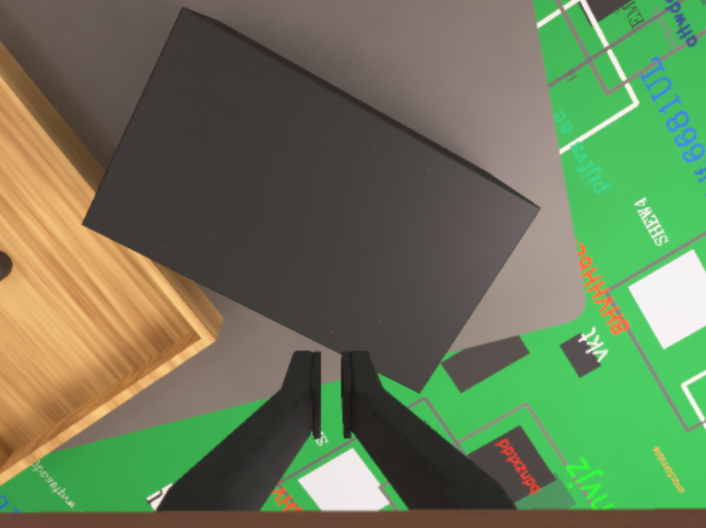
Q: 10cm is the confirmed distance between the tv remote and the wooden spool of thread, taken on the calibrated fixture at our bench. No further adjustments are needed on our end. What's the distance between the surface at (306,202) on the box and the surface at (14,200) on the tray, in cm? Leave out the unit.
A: 19.4
